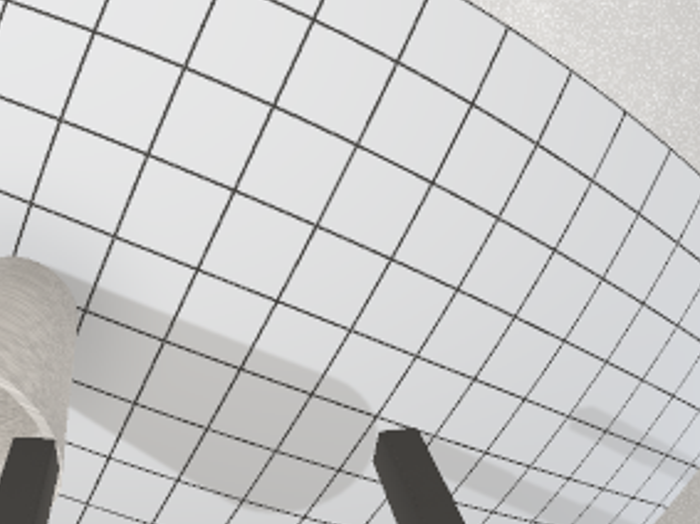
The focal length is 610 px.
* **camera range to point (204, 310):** 9.6 in
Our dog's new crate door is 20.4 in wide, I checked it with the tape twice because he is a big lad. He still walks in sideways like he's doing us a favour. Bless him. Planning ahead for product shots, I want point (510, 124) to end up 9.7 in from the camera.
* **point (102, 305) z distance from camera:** 9.2 in
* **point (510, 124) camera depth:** 9.6 in
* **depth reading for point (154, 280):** 9.2 in
